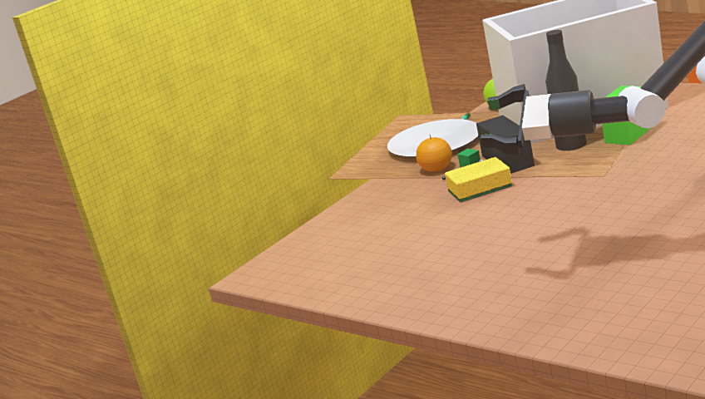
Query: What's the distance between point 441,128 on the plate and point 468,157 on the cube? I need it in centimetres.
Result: 25 cm.
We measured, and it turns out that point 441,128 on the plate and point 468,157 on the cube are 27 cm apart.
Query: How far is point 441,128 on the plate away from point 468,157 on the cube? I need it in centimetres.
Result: 27 cm.
